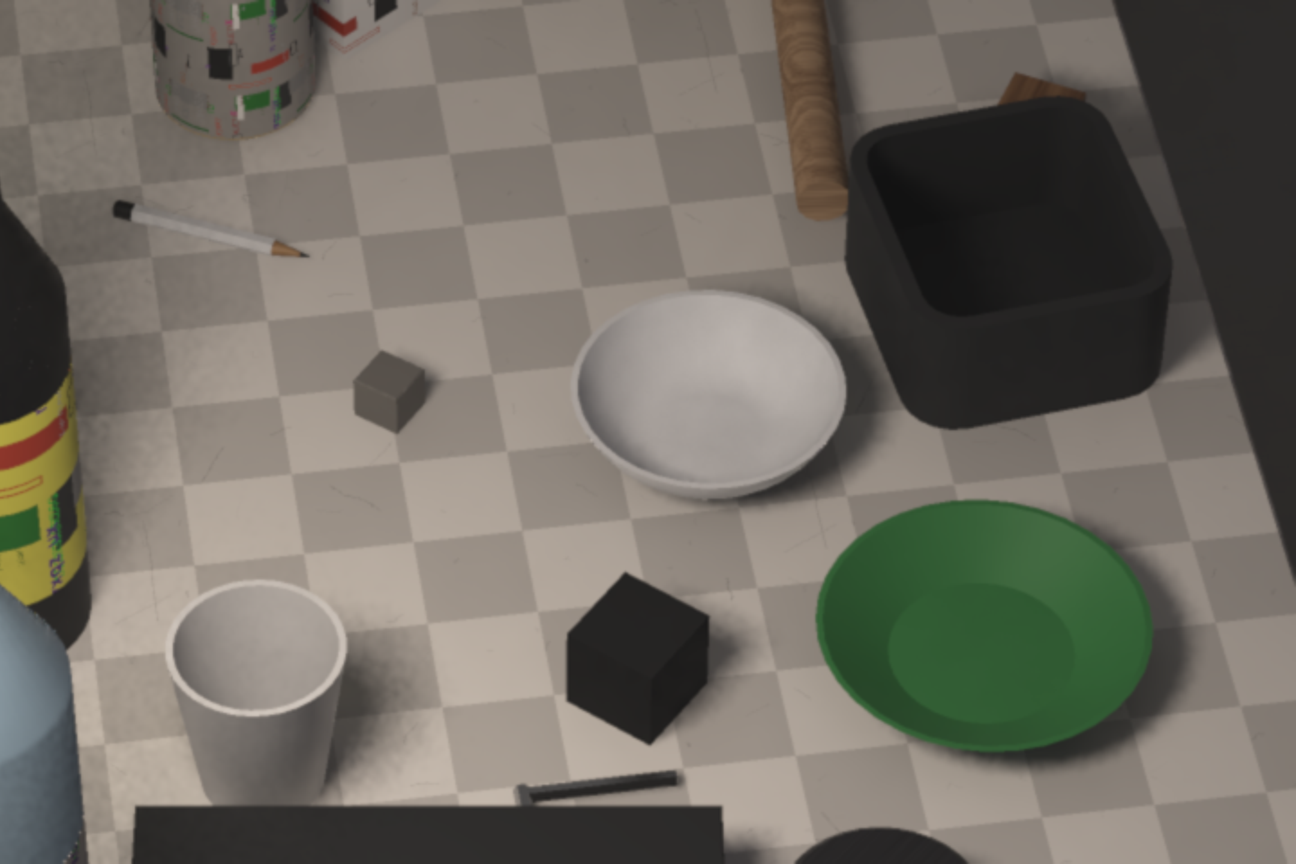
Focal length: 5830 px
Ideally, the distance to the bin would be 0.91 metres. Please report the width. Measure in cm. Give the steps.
Distance ≈ 256.8 cm
Endpoints: (855, 290), (1162, 233)
Size in pixels = √((1162 − 855)² + (290 − 233)²) = 312 px
Actual size = distance × size in pixels / focal length = 256.8 × 312 / 5830 = 13.7 cm
